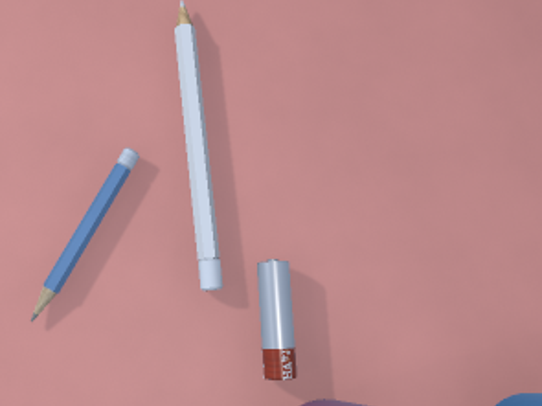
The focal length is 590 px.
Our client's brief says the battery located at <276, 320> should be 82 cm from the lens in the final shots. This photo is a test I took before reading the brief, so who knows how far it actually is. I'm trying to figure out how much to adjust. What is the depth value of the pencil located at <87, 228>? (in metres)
Around 0.252 m.

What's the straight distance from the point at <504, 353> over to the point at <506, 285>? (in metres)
Straight line: 0.031 m.

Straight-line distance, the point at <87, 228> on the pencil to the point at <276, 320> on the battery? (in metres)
Close to 0.091 m.

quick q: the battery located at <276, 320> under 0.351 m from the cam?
yes

